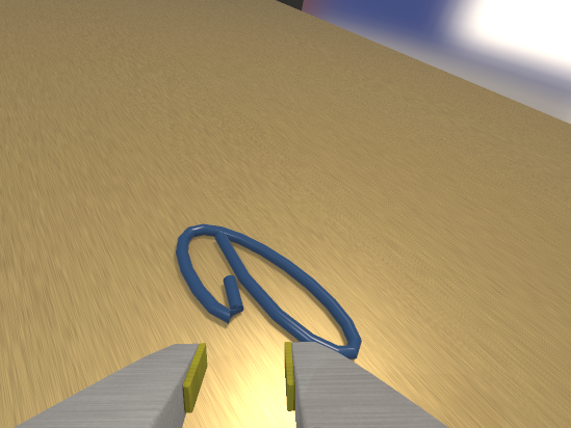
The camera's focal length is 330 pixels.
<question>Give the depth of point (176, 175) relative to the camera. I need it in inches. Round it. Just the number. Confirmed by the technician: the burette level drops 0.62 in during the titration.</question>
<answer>10</answer>
